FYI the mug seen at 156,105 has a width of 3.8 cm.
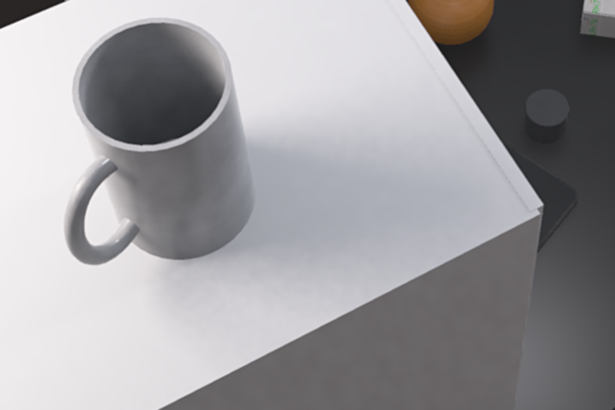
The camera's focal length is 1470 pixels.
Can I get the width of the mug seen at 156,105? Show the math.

Physical size = 3.8 cm (your figure)
No estimate is needed, so the answer is 3.8 cm.
